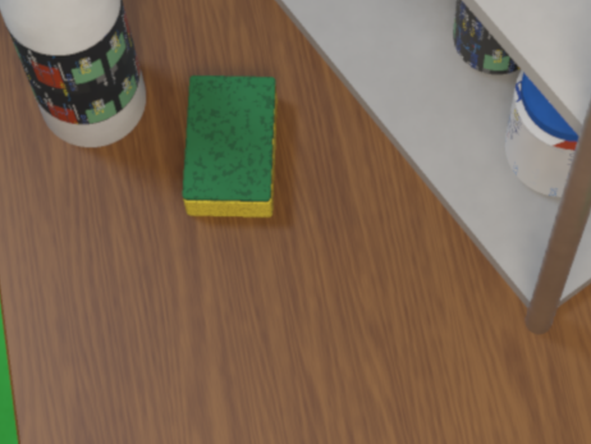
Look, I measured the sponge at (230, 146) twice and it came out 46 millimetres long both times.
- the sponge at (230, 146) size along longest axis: 46 millimetres
